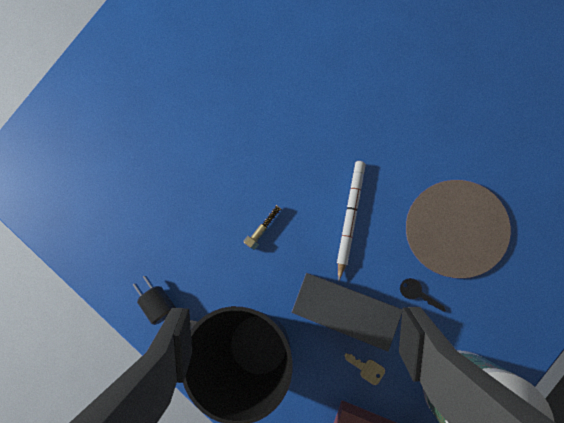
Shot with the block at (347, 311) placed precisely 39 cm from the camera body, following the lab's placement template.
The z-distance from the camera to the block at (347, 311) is 39 cm.
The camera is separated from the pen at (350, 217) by 42 cm.
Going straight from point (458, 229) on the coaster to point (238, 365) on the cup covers 24 cm.
